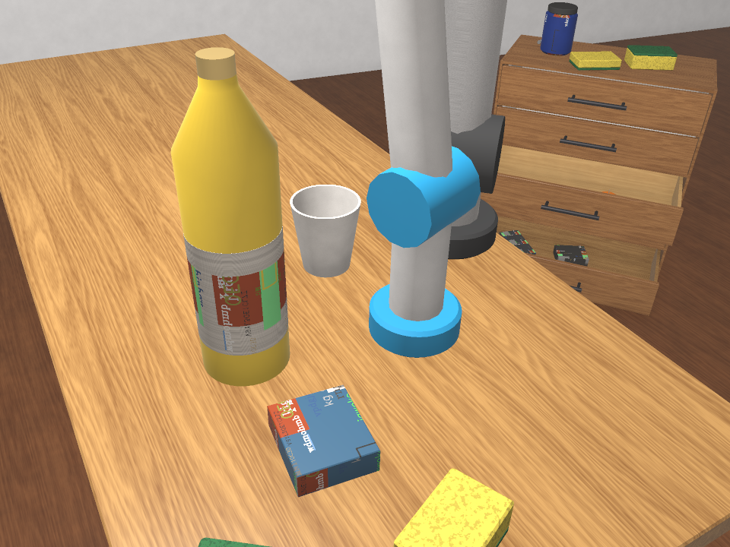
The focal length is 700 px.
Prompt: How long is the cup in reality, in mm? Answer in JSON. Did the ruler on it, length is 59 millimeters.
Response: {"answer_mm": 59}

